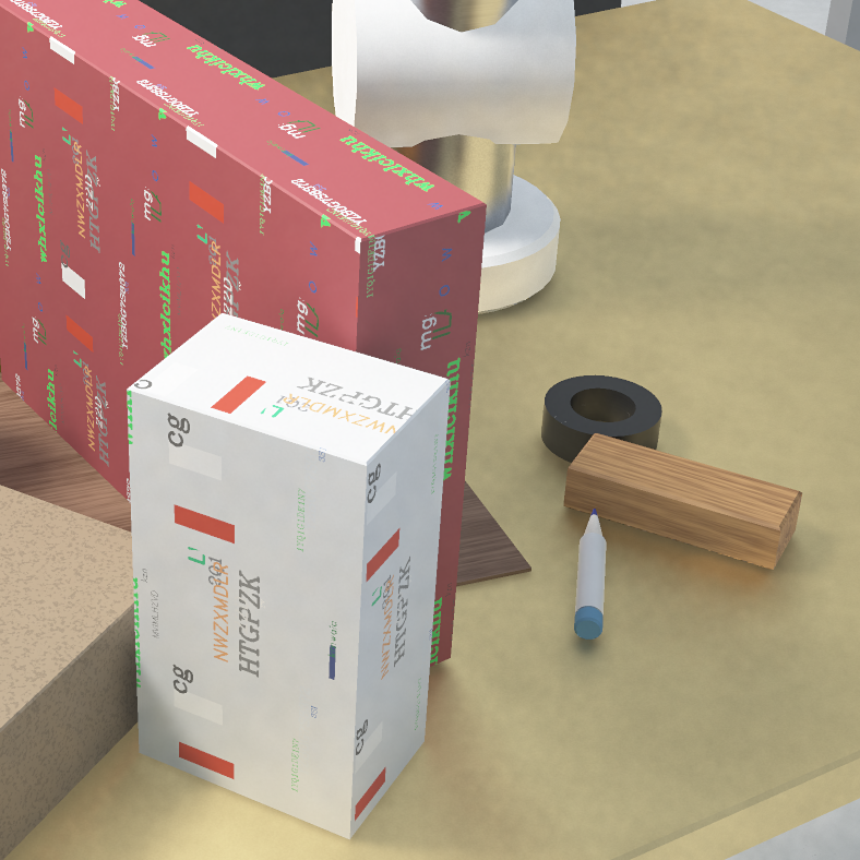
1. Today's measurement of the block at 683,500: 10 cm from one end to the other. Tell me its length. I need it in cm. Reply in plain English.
According to the information above, 10 centimeters.
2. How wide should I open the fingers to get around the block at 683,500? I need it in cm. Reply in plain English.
3.7 centimeters
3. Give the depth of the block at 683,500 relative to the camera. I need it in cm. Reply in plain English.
That's 82.2 centimeters.
